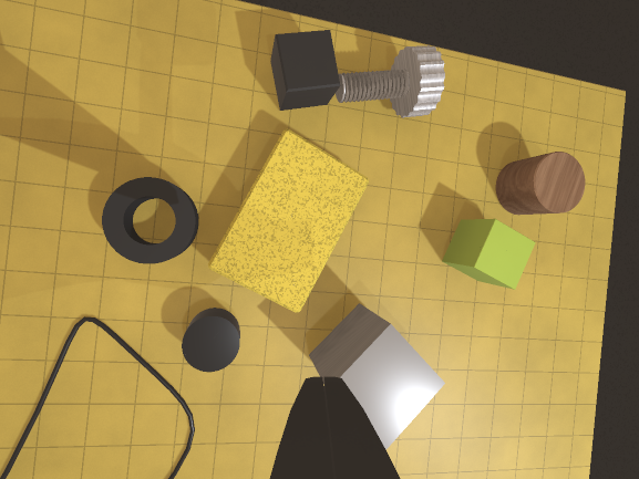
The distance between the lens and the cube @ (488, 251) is 24.7 cm.
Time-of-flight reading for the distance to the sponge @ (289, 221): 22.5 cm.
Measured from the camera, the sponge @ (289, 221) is 22.5 cm away.
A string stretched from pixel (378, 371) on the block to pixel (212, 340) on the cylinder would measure 11 cm.
